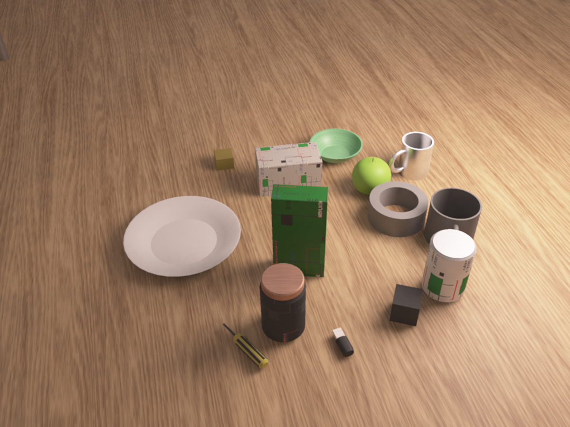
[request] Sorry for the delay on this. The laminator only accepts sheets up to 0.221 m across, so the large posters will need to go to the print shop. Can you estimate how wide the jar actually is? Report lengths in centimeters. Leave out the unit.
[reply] 6.9
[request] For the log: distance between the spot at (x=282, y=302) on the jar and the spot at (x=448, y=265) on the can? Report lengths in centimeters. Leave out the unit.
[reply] 27.9
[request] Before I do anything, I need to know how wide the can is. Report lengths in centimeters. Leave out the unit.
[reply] 7.1
